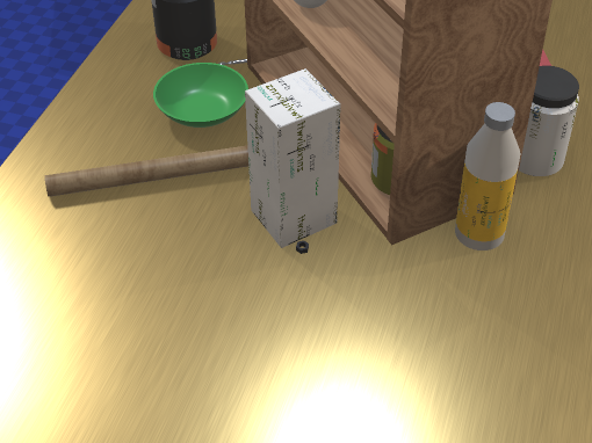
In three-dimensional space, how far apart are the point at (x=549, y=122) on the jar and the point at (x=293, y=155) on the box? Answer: 31 centimeters
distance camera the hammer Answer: 117.4 centimeters
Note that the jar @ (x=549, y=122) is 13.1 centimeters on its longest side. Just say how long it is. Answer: 13.1 centimeters
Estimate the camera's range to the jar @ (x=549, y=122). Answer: 116.2 centimeters
